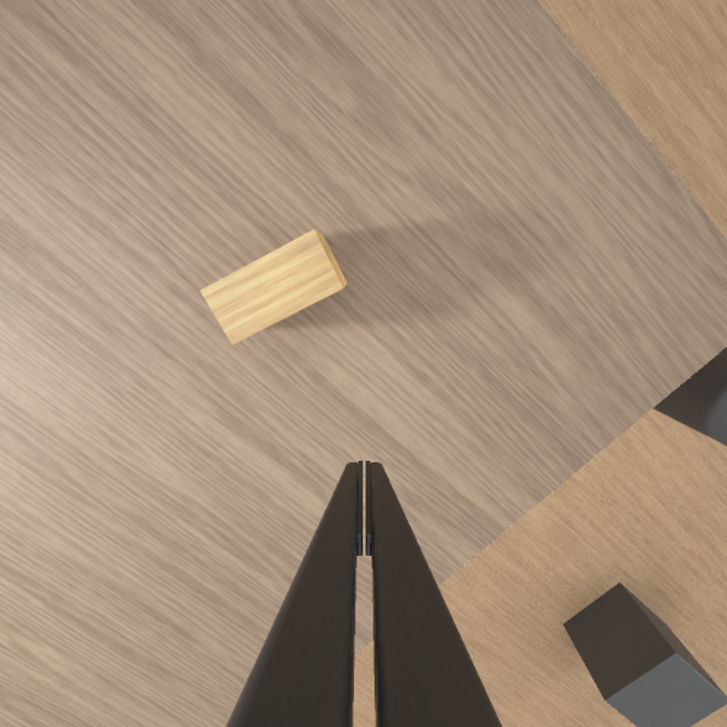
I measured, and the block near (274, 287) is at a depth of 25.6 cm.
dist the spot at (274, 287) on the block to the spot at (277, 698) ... 23.1 cm
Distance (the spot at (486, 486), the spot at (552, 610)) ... 142.2 cm
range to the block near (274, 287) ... 25.6 cm
